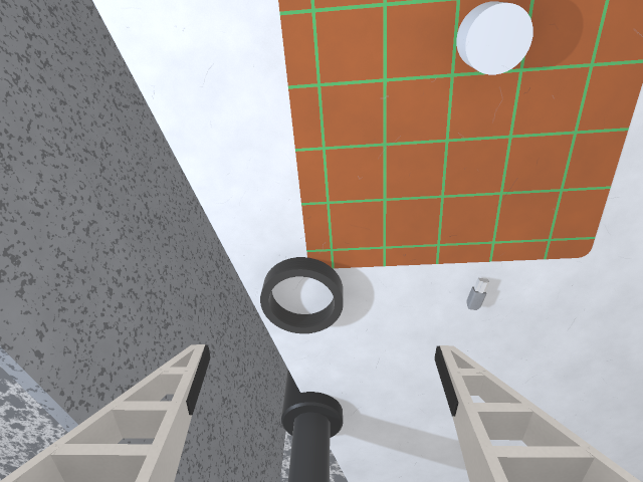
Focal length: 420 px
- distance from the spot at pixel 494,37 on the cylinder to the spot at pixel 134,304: 559 millimeters.
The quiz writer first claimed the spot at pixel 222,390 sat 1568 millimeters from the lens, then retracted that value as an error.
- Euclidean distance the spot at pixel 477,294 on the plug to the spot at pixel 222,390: 529 millimeters.
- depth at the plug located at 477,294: 483 millimeters.
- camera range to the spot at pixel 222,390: 794 millimeters.
